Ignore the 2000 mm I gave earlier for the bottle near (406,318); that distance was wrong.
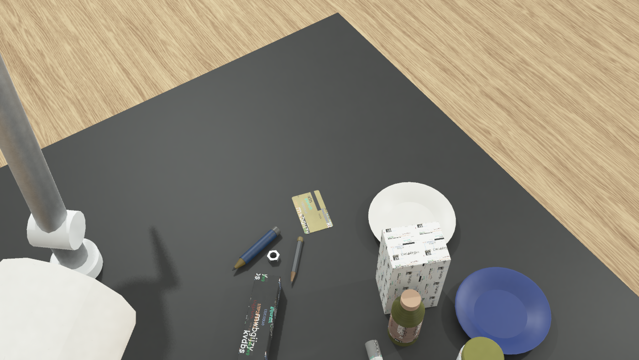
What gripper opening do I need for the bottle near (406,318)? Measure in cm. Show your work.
Depth ≈ 104.6 cm
Edge pixels: (391, 313), (422, 321)
Apparent size = √((422 − 391)² + (321 − 313)²) = 32 px
Focal length ≈ 680 px
Real size = depth × apparent size / focal length = 104.6 × 32 / 680 = 4.9 cm
